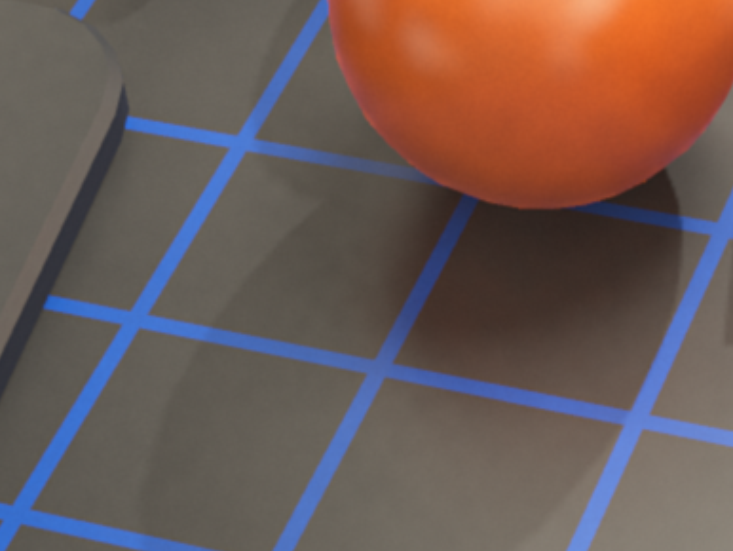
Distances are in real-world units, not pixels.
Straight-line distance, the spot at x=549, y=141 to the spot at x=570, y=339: 3.4 cm.
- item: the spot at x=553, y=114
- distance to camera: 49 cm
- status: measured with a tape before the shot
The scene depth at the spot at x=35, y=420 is 51.1 cm.
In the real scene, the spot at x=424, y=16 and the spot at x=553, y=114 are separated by 2.2 cm, point to point.
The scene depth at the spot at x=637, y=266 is 51.6 cm.
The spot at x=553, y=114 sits 49 cm from the camera.
